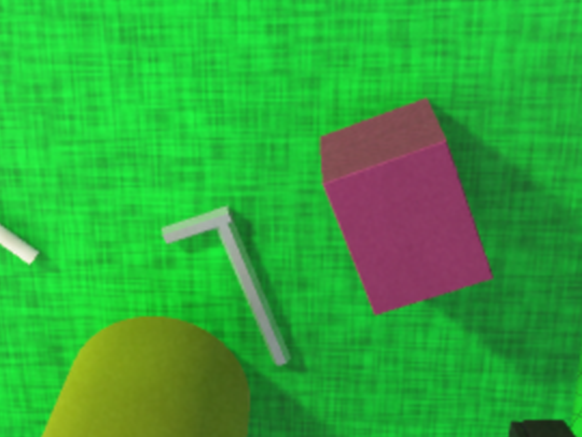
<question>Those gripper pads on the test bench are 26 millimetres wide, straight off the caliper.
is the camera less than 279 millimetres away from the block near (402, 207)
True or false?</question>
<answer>false</answer>
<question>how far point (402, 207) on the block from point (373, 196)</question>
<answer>11 millimetres</answer>
